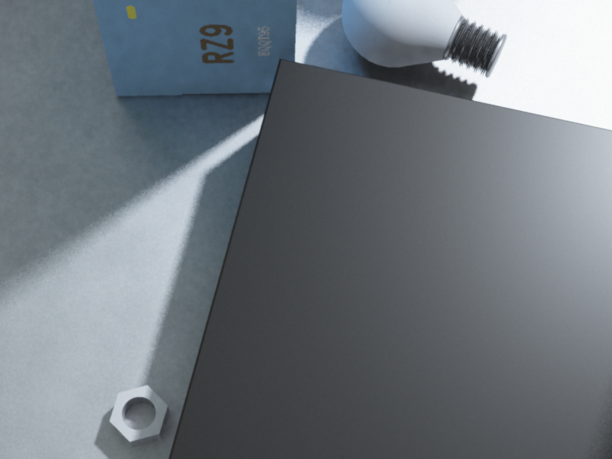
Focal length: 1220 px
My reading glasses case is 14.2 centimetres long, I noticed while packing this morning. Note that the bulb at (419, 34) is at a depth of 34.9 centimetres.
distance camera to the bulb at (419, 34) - 34.9 centimetres
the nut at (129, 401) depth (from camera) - 32.5 centimetres
